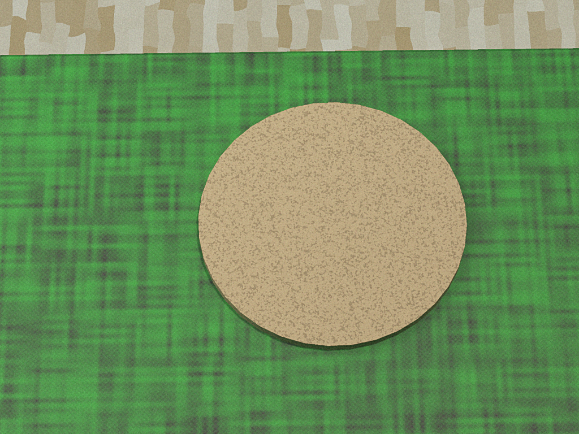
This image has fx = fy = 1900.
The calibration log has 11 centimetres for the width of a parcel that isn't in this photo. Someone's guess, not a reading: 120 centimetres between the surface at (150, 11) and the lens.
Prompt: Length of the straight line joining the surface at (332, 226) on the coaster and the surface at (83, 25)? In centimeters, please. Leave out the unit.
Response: 91.9

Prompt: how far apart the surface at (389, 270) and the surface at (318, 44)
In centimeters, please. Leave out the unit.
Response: 89.9

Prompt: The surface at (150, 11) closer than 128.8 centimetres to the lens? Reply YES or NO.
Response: NO

